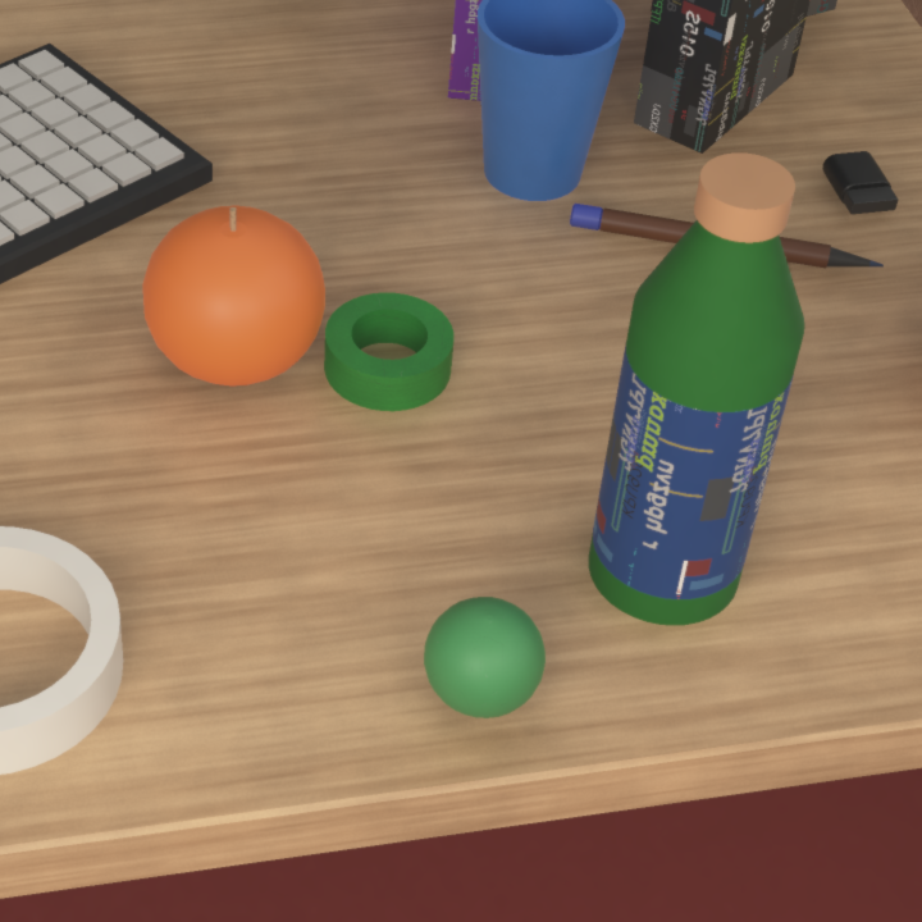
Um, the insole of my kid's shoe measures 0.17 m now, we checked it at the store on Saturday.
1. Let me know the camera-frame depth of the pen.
0.885 m
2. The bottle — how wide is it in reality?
0.056 m
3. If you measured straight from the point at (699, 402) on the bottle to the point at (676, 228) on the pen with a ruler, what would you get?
0.252 m
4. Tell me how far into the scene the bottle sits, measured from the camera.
0.651 m
